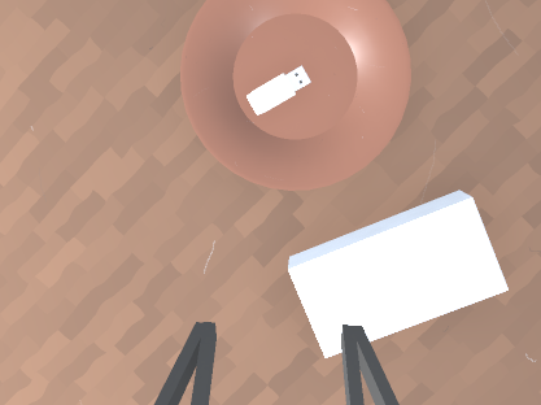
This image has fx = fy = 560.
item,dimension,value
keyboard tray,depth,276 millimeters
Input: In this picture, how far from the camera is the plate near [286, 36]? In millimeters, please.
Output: I'd estimate 354 millimeters.
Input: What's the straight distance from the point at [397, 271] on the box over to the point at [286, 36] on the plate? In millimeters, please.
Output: About 163 millimeters apart.
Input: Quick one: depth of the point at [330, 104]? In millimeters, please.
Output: I'd estimate 360 millimeters.
